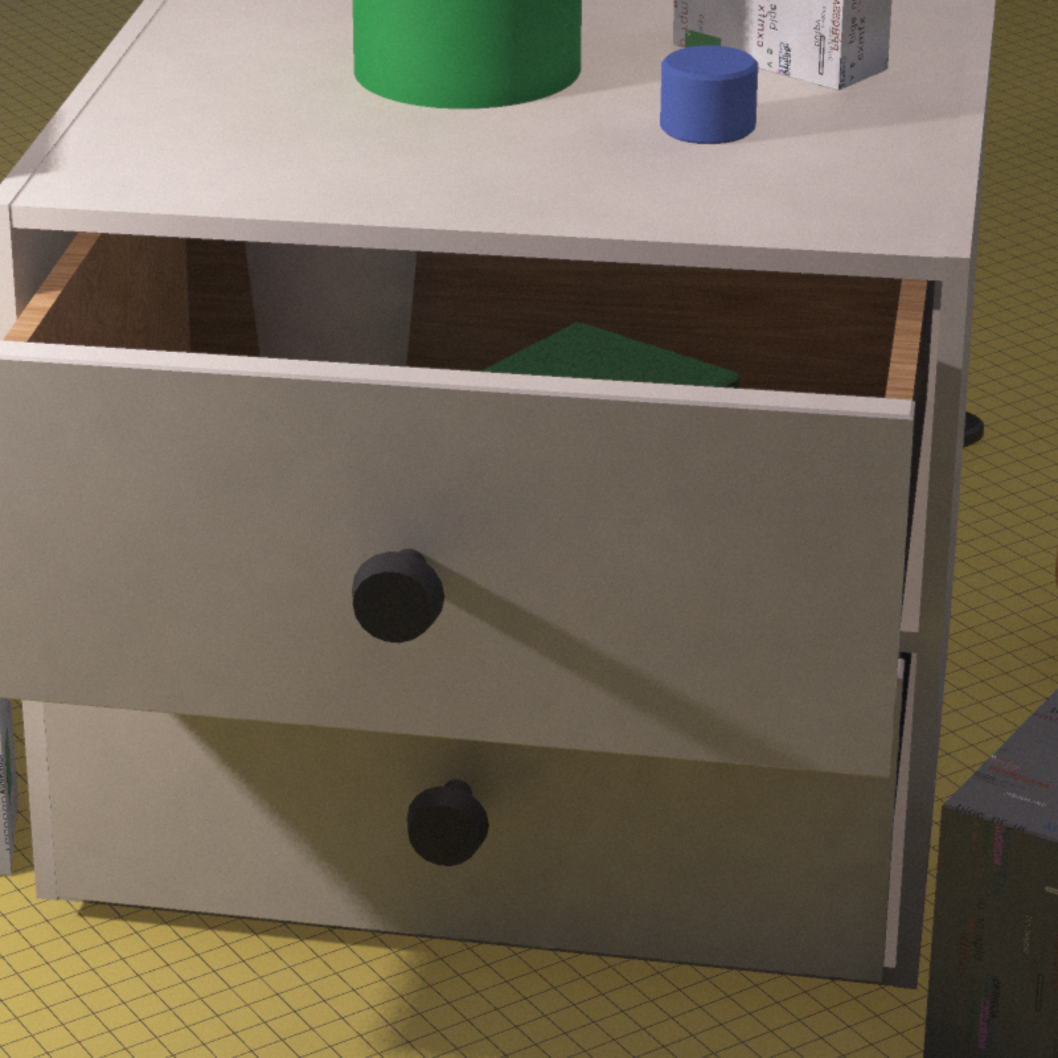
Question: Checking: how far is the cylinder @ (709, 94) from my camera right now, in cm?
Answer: 110.7 centimeters

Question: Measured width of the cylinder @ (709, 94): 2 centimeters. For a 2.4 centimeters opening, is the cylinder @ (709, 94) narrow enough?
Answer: Yes

